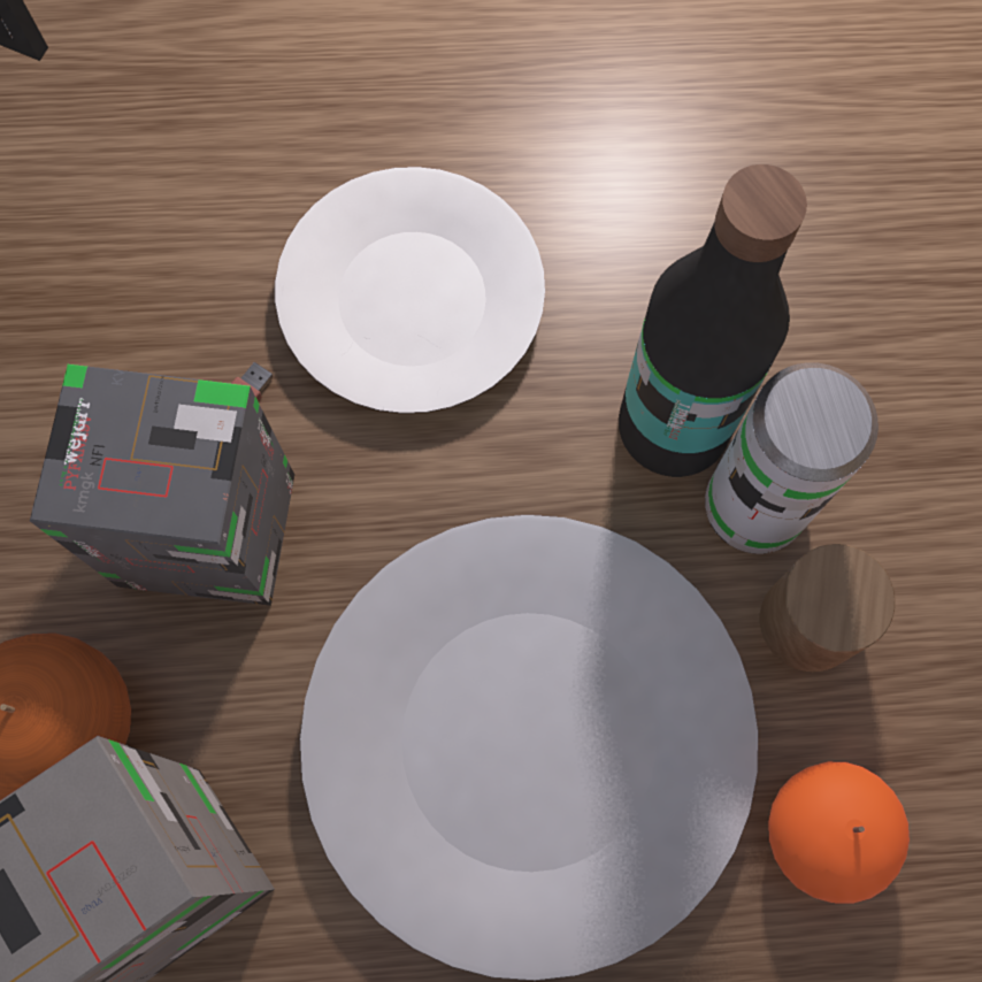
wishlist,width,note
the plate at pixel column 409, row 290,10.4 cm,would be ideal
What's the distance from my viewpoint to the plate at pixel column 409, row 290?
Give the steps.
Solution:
Actual span ≈ 14.1 cm
Opposite edges: (276, 296), (543, 283)
Span in the image = sqrt((543 - 276)^2 + (296 - 283)^2) = 267 px
Focal length ≈ 1260 px
Distance from the camera = focal length * actual span / span in the image = 1260 * 14.1 / 267 = 66.5 cm
